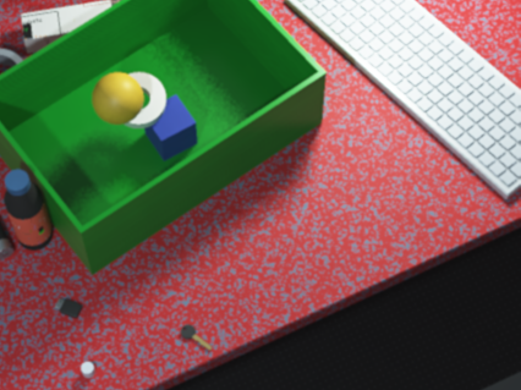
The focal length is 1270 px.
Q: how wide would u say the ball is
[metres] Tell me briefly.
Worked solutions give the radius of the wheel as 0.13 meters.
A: The ball: about 0.07 meters.
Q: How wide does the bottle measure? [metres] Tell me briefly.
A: 0.05 meters, roughly.
